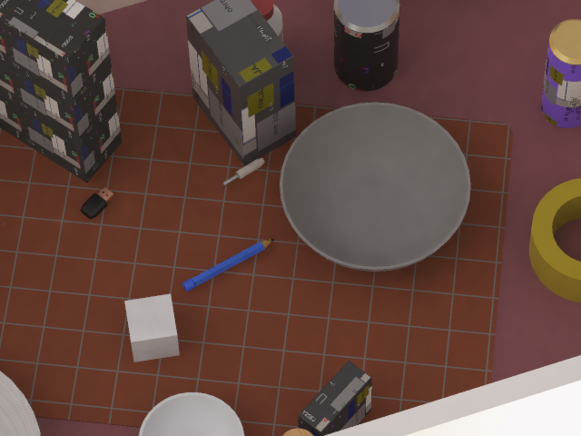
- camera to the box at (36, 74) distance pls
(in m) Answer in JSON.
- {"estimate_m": 2.7}
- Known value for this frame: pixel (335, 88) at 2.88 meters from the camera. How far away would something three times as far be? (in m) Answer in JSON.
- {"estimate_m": 8.64}
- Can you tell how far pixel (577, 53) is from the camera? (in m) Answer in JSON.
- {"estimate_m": 2.74}
